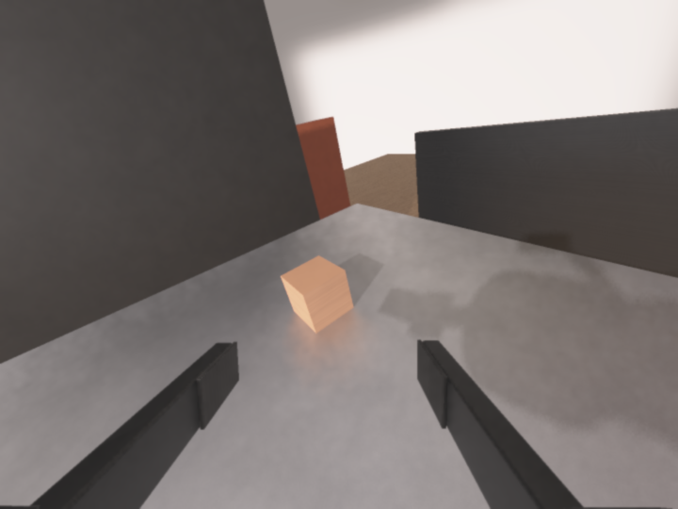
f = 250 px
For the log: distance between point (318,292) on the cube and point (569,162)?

roughly 0.52 metres

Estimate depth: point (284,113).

roughly 0.7 metres

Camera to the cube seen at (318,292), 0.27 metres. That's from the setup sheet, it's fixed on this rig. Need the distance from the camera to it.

0.27 metres

